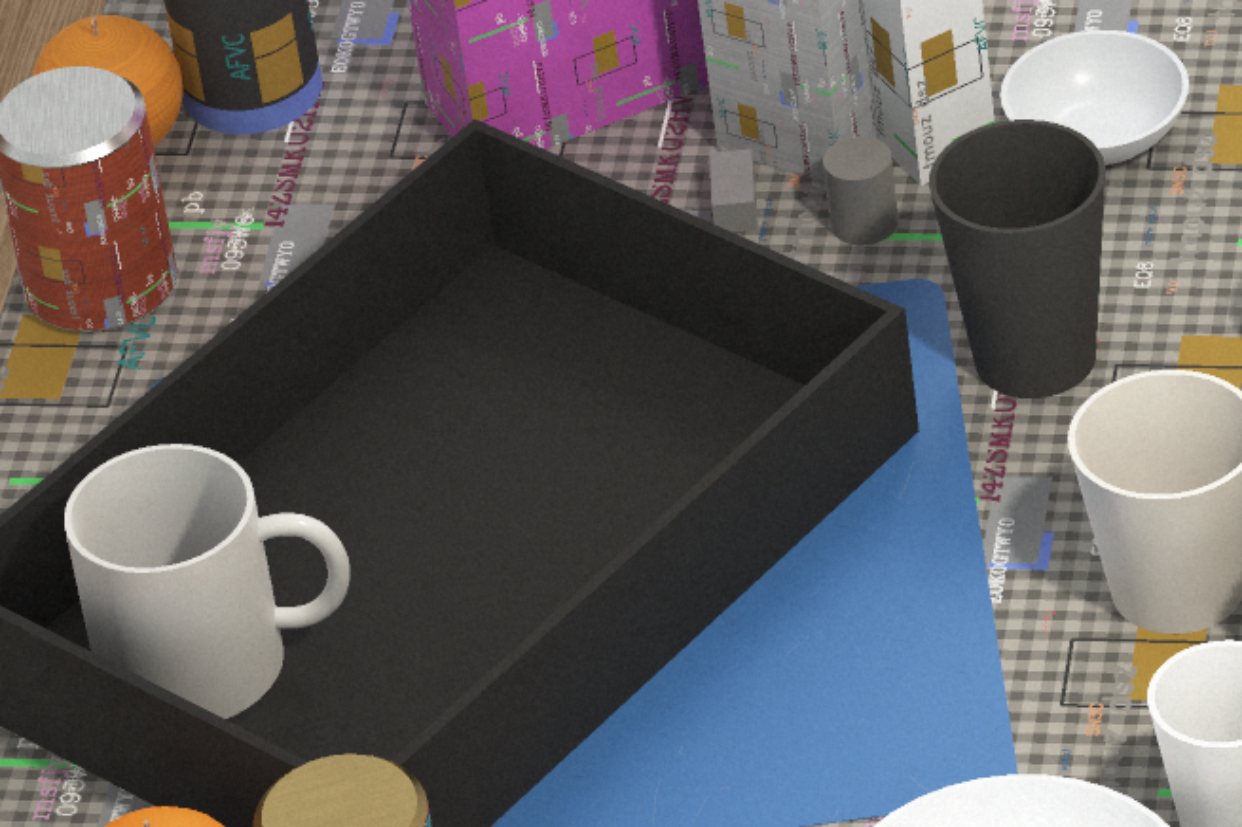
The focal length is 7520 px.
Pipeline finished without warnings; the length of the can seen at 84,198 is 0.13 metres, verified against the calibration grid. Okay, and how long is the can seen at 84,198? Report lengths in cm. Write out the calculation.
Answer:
Actual size ≈ 13.0 cm (from the question)
No estimate is needed, so the answer is 13.0 cm.
